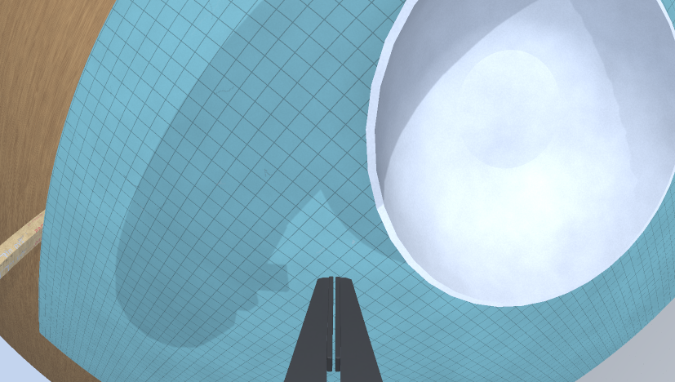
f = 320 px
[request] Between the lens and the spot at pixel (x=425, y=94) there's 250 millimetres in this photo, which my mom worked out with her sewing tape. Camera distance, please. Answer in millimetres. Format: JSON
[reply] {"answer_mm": 250}
